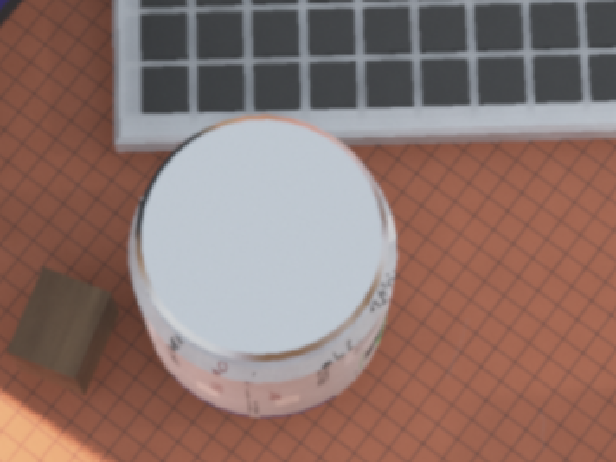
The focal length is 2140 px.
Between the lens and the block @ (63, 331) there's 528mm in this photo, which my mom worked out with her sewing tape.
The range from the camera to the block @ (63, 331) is 528mm.
